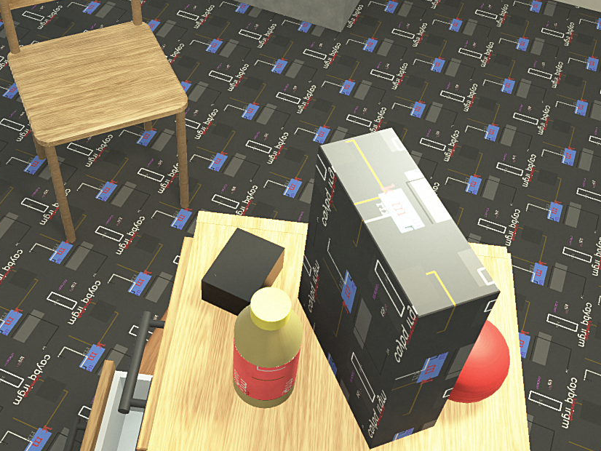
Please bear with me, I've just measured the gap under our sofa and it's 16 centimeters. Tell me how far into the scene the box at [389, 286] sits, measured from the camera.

52.1 centimeters

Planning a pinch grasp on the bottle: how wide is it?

5.2 centimeters

